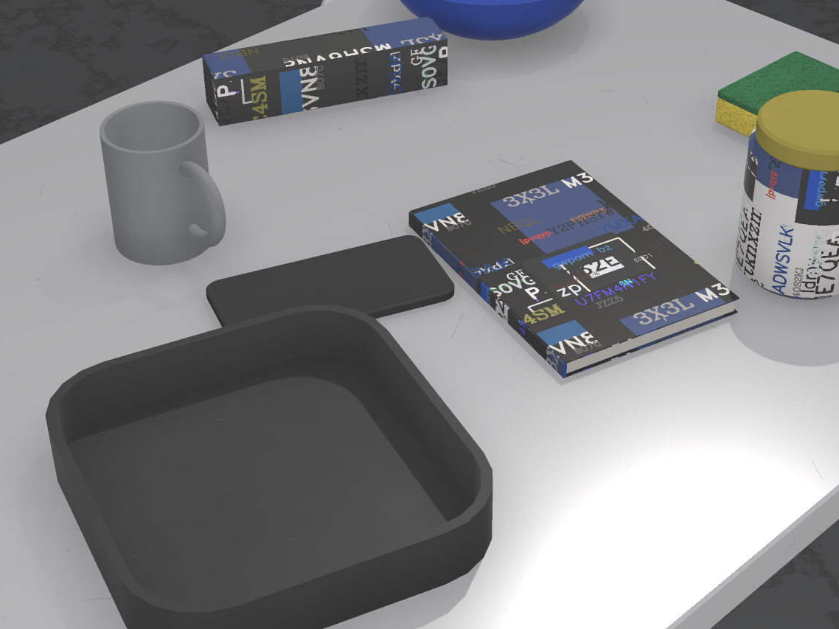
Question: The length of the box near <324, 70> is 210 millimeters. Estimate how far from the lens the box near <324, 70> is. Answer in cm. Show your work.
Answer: Physical span = 21.0 cm (your figure)
Edge pixels: (205, 91), (447, 50)
Apparent span = √((447 − 205)² + (91 − 50)²) = 245 px
Focal length ≈ 1700 px
Distance from the camera = focal length × physical span ÷ apparent span = 1700 × 21.0 ÷ 245 = 145.7 cm
